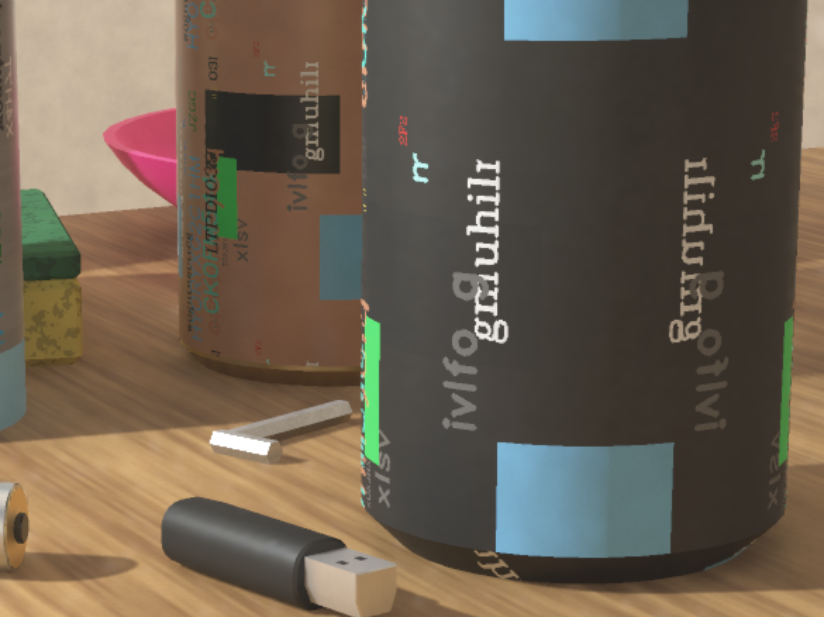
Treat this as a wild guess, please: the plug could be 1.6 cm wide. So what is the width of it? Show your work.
Distance from the camera ≈ 43.4 cm
Endpoints: (266, 594), (290, 524)
Span in pixels = sqrt((290 - 266)^2 + (594 - 524)^2) = 74 px
Focal length ≈ 2860 px
Physical span = distance from the camera * span in pixels / focal length = 43.4 * 74 / 2860 = 1.1 cm
